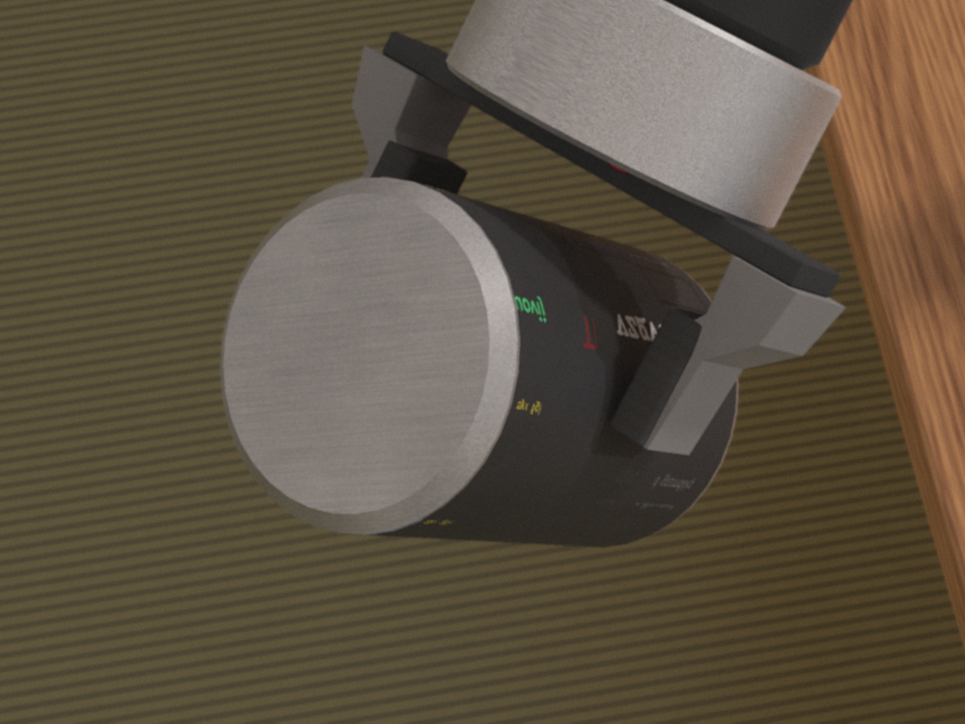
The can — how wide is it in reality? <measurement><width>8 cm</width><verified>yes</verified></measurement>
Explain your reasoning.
Real size = 8.0 cm (as stated)
So the width is 8.0 cm.
